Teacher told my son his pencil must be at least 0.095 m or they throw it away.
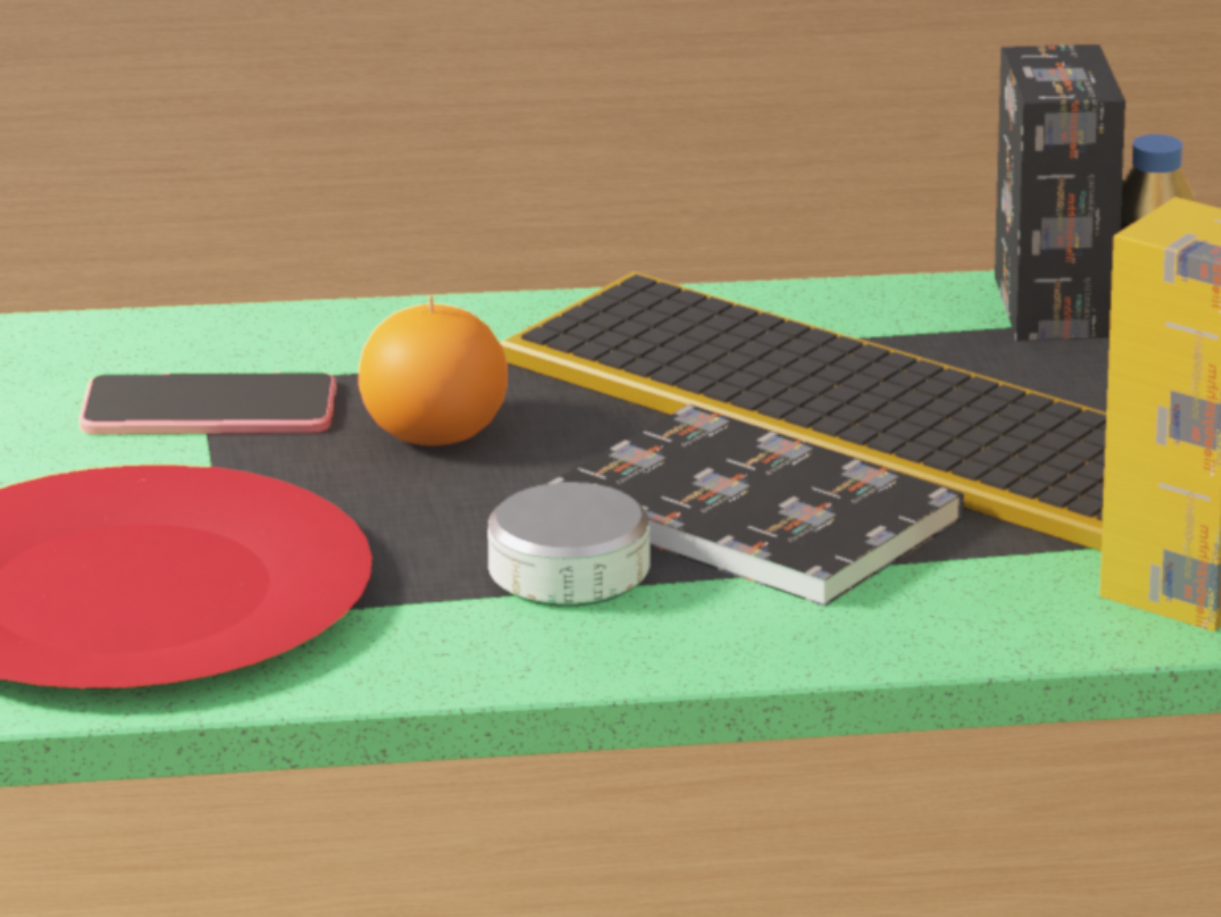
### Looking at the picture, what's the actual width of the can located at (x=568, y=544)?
0.08 m.

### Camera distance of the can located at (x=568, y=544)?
2.34 m.

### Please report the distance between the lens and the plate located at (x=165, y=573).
2.37 m.

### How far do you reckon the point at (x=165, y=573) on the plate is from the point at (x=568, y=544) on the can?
0.22 m.

